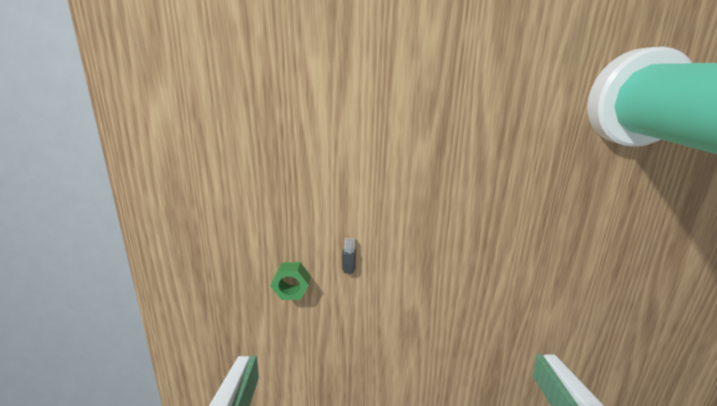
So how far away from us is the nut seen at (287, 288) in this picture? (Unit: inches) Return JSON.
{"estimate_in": 16.6}

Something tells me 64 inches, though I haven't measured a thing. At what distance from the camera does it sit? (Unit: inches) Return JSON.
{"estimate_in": 16.6}

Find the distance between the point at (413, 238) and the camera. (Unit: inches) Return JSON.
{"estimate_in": 16.1}

